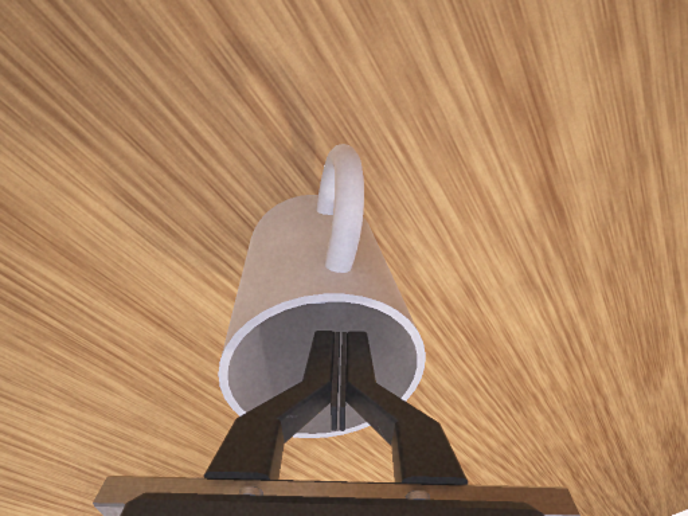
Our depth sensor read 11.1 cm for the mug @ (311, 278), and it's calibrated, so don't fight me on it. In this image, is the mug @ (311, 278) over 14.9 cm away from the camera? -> no
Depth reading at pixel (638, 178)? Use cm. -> 20.3 cm
